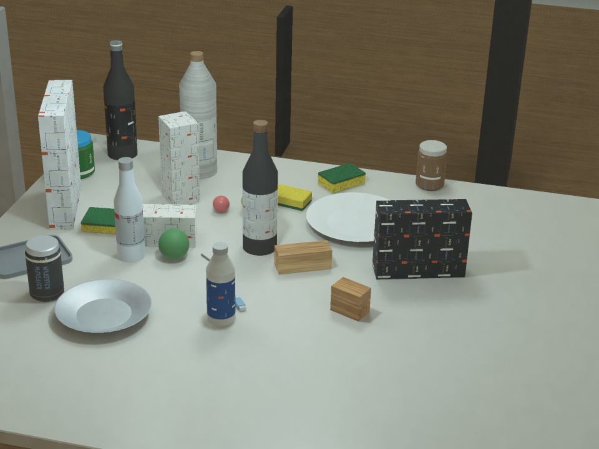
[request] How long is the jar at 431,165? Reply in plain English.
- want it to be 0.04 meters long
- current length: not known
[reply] The longest visible dimension of the jar at 431,165 is 0.12 meters.
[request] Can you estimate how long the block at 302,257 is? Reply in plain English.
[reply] Along its longest axis, the block at 302,257 measures 0.12 meters.
